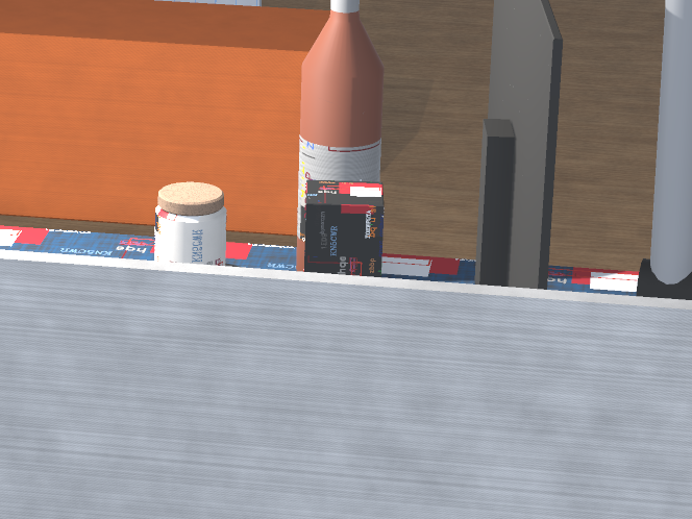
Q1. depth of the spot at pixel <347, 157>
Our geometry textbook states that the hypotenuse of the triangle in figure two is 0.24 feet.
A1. It's 9.2 feet away.

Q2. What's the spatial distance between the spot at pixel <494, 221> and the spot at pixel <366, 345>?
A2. Close to 1.4 feet.

